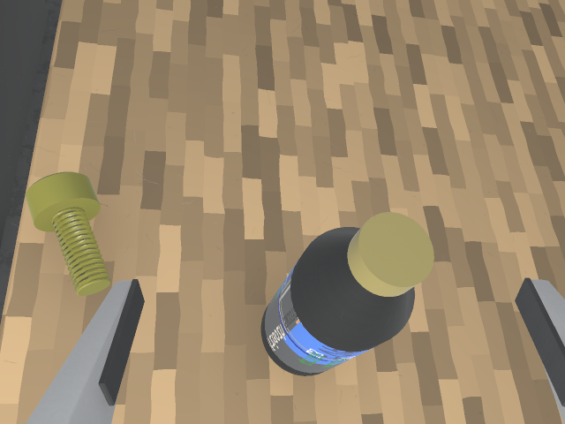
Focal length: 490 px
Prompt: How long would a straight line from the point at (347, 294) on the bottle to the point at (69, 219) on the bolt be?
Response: Approximately 6.9 inches

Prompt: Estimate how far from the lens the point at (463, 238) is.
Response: Approximately 14.3 inches

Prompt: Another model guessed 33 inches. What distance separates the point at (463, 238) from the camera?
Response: Approximately 14.3 inches

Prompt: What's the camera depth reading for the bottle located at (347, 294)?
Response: Approximately 7.7 inches

